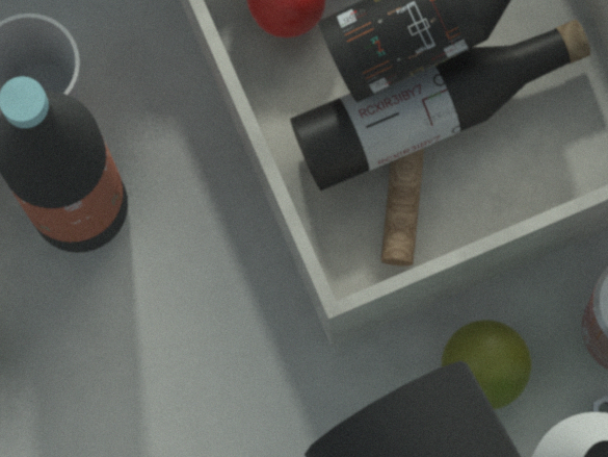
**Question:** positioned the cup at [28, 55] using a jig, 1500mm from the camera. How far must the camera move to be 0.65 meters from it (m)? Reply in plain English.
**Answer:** It works out to 0.85 meters.

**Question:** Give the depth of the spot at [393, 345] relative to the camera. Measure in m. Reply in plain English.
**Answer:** The range from the camera to the spot at [393, 345] is 1.47 meters.

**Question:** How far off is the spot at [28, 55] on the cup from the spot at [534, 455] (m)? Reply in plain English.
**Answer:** The segment joining the spot at [28, 55] on the cup and the spot at [534, 455] has a length of 0.44 meters.

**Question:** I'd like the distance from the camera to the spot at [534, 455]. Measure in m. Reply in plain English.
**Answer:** The distance from the camera to the spot at [534, 455] is 1.26 meters.

